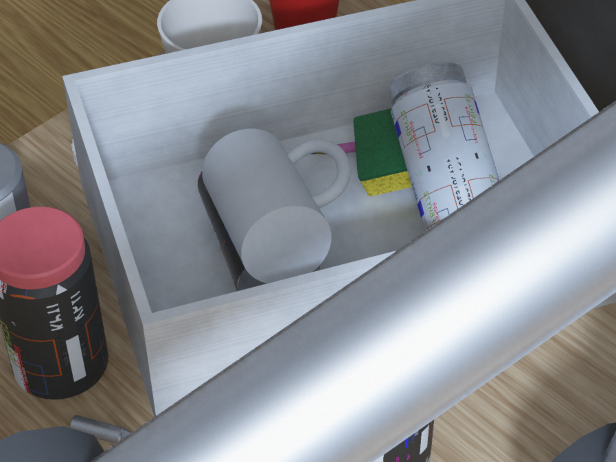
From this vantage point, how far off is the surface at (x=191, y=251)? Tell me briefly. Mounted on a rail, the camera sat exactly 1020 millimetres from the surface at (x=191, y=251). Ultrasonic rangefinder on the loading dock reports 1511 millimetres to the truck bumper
The answer is 1020 millimetres.
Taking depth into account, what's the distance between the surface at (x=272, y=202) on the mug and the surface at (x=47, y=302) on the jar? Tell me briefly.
Straight line: 142 millimetres.
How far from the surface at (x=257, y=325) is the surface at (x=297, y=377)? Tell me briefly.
I get 387 millimetres.
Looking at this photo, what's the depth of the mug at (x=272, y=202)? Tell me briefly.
875 millimetres.
